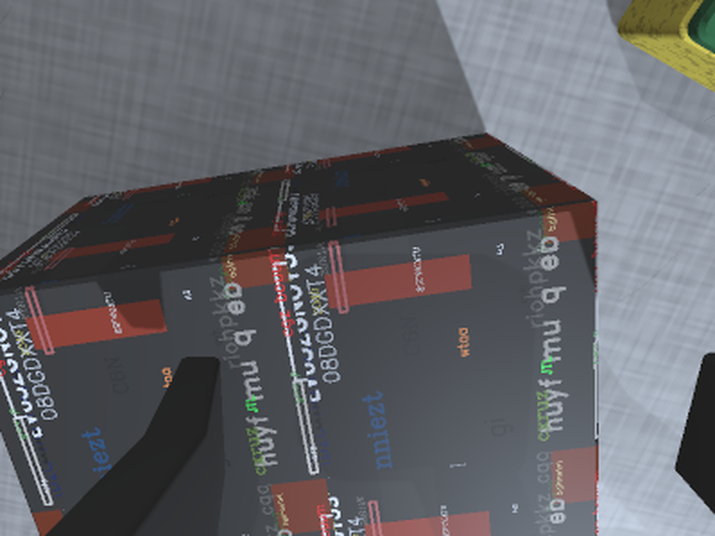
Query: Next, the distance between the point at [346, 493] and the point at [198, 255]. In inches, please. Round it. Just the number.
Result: 2
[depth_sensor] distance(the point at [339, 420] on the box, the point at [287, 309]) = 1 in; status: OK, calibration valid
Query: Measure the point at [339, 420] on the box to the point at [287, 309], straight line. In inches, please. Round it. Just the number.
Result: 1
